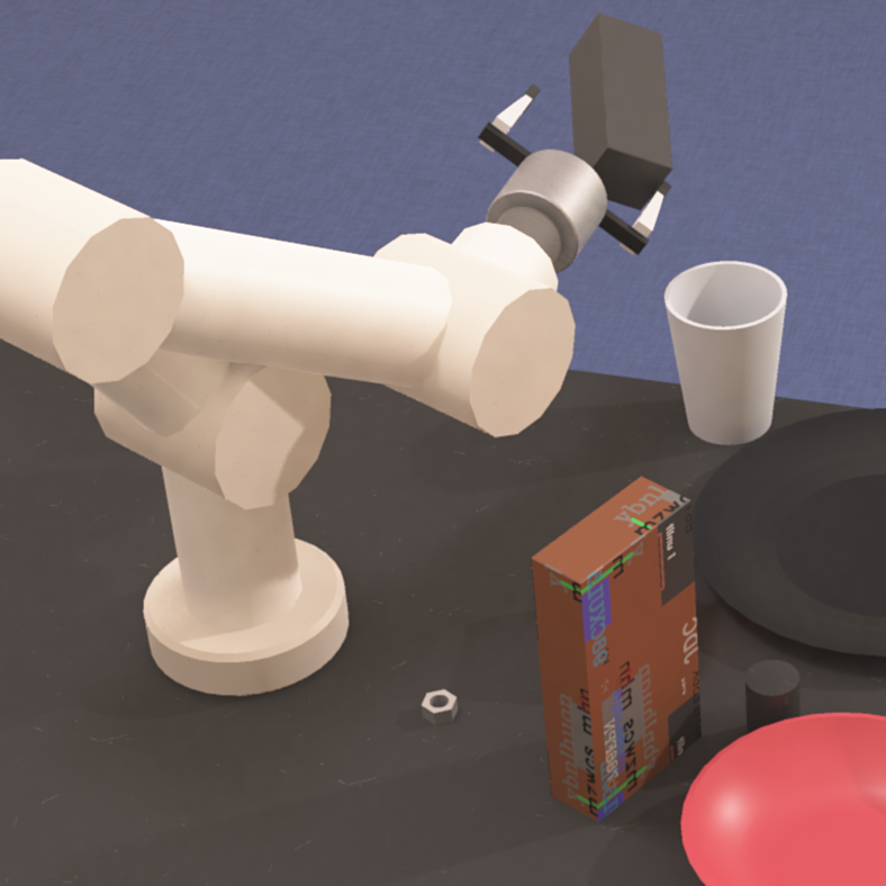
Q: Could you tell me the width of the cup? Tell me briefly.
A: The cup: about 0.07 metres.
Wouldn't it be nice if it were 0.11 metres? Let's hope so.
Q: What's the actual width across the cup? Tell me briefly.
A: Something like 0.07 metres.
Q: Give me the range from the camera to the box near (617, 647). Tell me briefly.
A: Maybe 1.7 metres.
